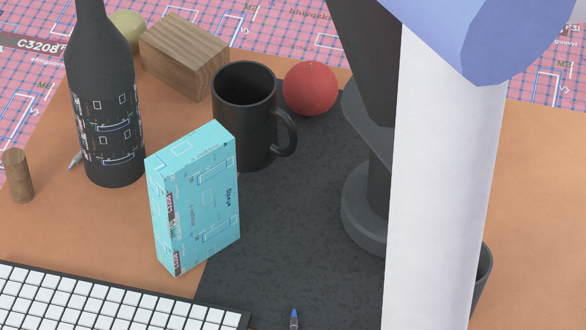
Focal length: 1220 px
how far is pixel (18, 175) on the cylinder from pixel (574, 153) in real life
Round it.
Roughly 67cm

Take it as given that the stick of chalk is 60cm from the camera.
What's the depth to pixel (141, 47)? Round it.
Roughly 157cm

